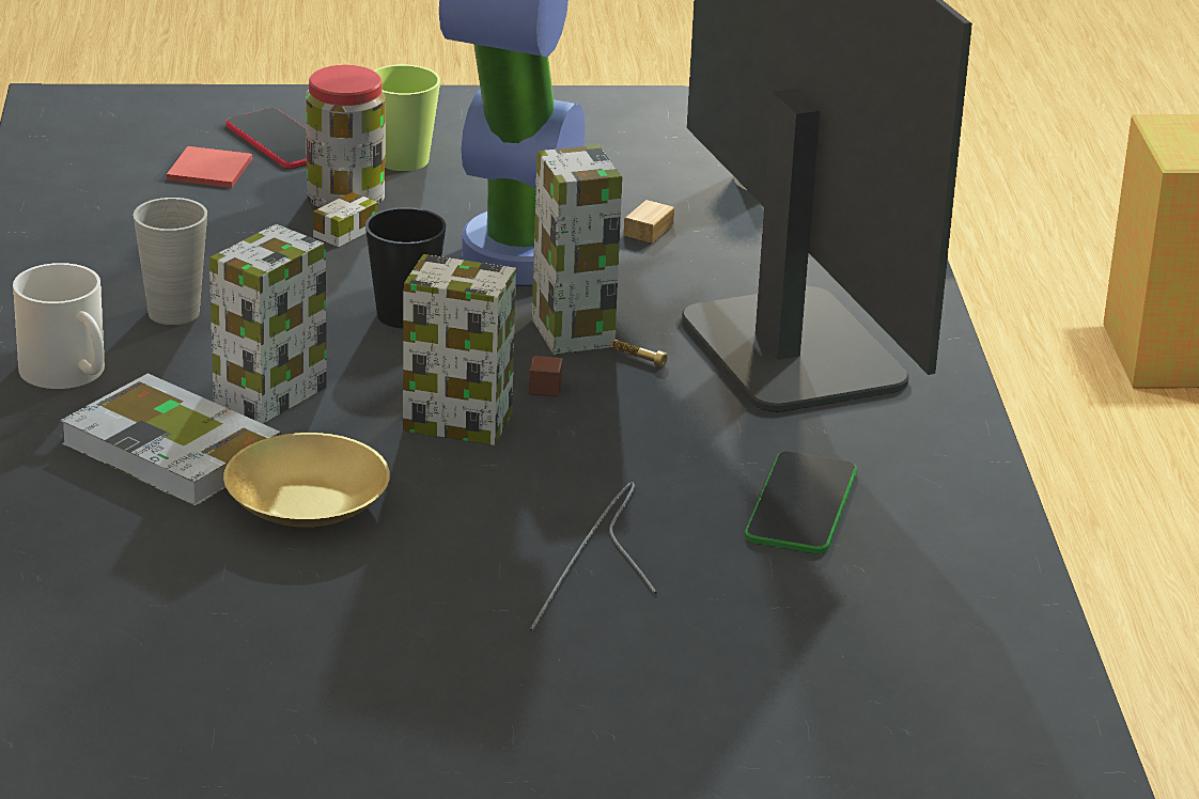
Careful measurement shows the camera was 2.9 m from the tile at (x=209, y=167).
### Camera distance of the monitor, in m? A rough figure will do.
2.5 m.

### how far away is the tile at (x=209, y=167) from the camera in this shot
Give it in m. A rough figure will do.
2.9 m.

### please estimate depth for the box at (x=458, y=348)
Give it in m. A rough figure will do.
2.4 m.

